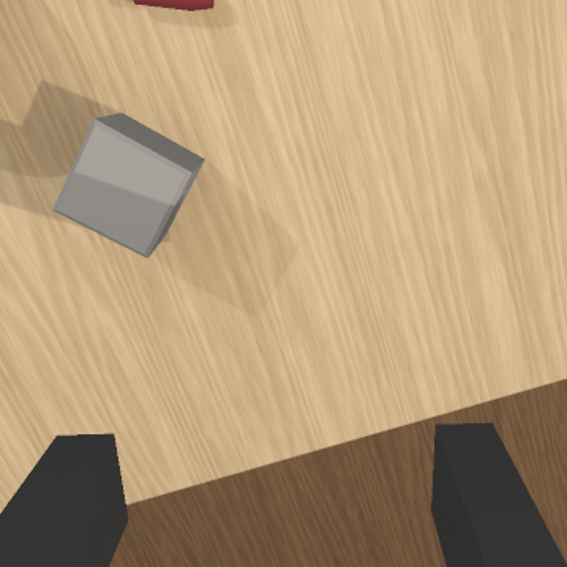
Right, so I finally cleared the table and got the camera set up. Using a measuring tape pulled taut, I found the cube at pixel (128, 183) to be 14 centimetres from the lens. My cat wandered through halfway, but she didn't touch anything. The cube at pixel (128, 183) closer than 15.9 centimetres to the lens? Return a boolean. True
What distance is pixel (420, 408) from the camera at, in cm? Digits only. 19.2
